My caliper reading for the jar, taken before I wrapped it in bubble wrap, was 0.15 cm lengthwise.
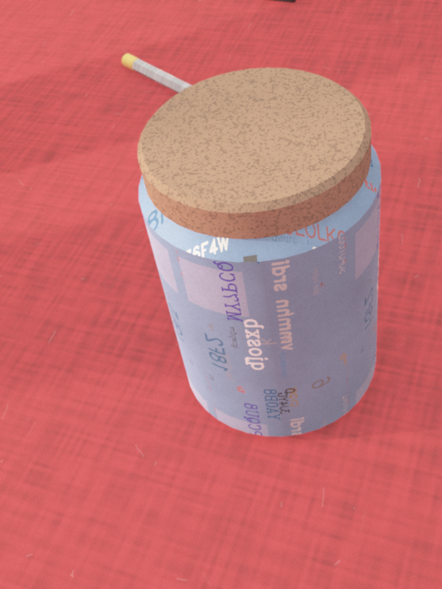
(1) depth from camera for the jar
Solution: 0.244 m
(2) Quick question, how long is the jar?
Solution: 0.15 cm can't be right. It looks like about 0.147 m.
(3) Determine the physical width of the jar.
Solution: 0.082 m
